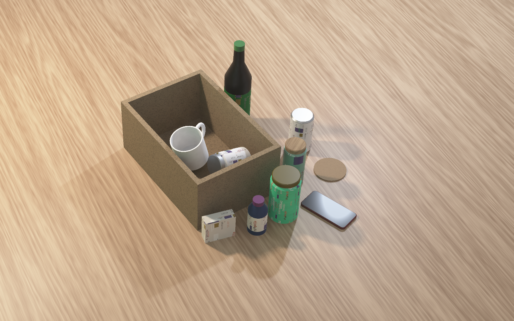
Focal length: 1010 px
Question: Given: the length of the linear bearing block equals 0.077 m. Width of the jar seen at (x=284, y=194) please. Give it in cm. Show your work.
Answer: Distance ≈ 261.1 cm
Edges: (269, 192), (299, 195)
Span in the image = sqrt((299 - 269)^2 + (195 - 192)^2) = 30 px
Real span = distance * span in the image / focal length = 261.1 * 30 / 1010 = 7.8 cm
